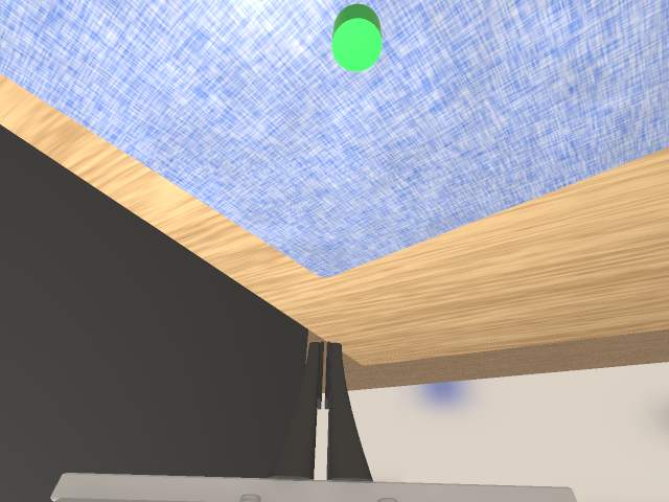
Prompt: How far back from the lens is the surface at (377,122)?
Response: 297 mm

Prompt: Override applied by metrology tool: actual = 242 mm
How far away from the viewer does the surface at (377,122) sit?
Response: 242 mm

